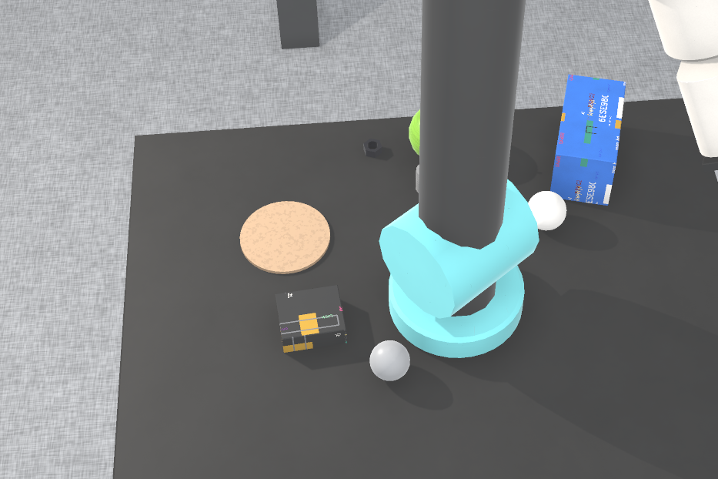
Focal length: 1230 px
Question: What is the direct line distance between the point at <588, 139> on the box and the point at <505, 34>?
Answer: around 0.402 meters

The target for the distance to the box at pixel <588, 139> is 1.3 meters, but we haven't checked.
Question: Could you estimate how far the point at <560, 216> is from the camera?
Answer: around 1.306 meters

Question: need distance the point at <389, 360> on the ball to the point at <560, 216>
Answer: around 0.26 meters

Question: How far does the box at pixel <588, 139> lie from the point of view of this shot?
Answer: around 1.316 meters

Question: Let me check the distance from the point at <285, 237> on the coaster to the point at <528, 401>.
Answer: around 0.322 meters

